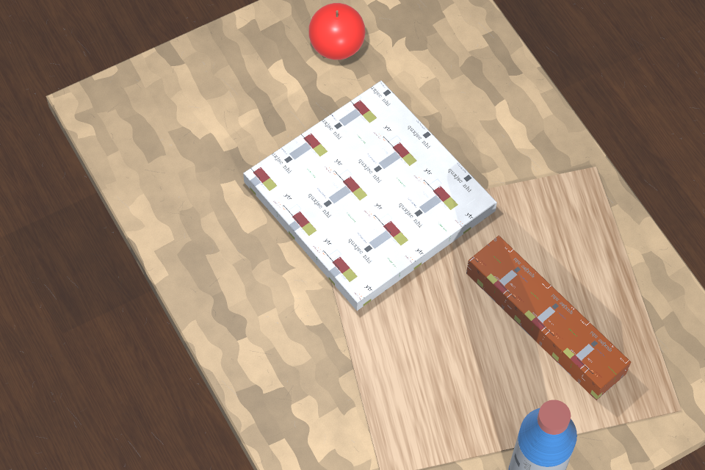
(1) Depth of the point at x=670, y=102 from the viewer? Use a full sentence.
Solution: The point at x=670, y=102 sits 2.71 meters from the camera.
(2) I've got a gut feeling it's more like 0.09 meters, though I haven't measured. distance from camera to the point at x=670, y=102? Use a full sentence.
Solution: The point at x=670, y=102 has a depth from the camera of 2.71 meters.
